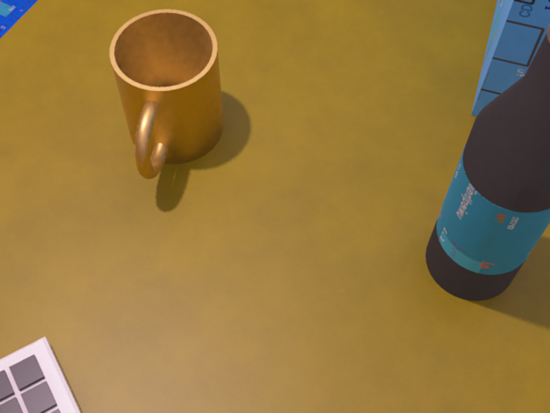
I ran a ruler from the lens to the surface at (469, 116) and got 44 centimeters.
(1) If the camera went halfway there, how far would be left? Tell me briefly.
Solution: That comes to 22 centimeters.
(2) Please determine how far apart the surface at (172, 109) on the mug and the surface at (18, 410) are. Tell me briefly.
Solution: It comes to 15.7 centimeters.
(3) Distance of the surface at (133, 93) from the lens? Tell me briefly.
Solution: The depth is 37.6 centimeters.
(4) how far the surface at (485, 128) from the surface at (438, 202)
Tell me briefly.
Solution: 11.8 centimeters
